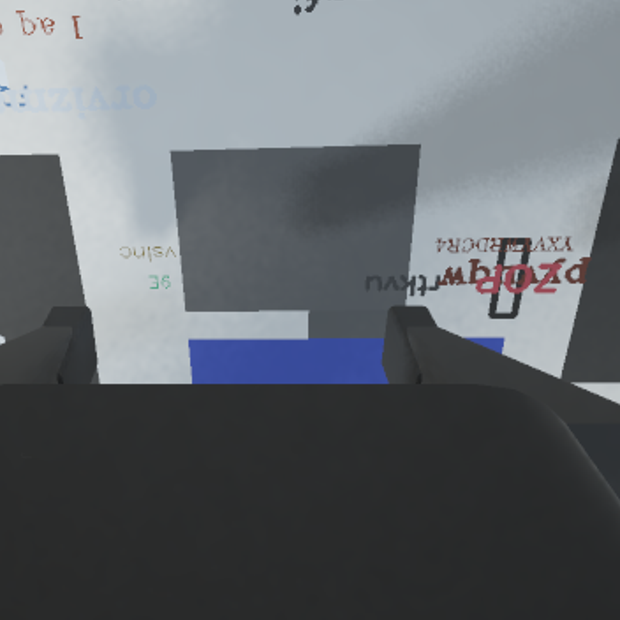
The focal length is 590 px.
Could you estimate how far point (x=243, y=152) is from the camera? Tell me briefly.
It's 5.4 in away.

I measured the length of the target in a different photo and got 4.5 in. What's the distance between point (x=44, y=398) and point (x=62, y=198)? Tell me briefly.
Approximately 3.5 in.

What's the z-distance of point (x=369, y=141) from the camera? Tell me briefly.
Maybe 5.4 in.

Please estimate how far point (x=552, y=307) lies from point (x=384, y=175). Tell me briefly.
I'd say 2.3 in.

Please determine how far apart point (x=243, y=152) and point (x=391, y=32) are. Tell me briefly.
Estimated: 1.6 in.

